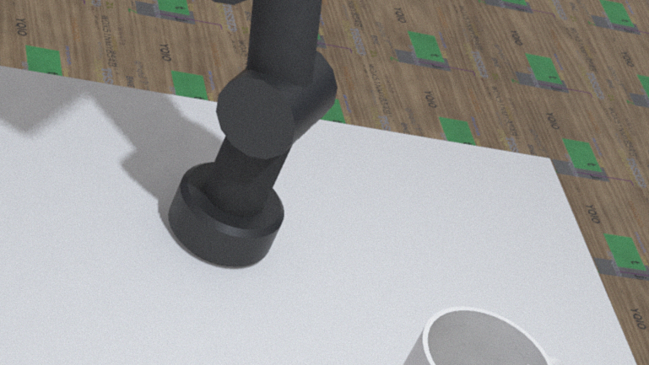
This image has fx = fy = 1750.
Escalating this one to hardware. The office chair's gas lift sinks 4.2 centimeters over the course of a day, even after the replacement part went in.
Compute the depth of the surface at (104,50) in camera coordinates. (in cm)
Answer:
263
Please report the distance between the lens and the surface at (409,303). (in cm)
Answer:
121.6
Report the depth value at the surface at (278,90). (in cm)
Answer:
108.7
